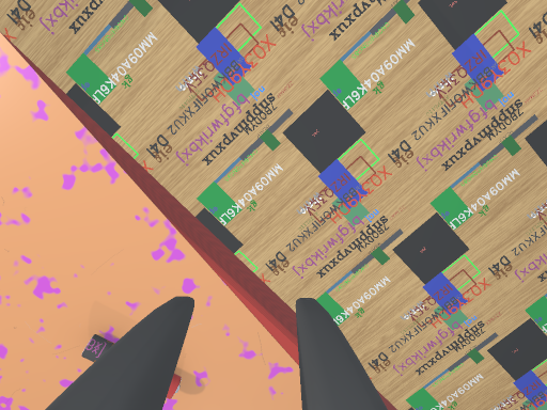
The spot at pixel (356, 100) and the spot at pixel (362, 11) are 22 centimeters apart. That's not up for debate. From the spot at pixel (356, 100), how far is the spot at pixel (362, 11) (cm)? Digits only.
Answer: 22
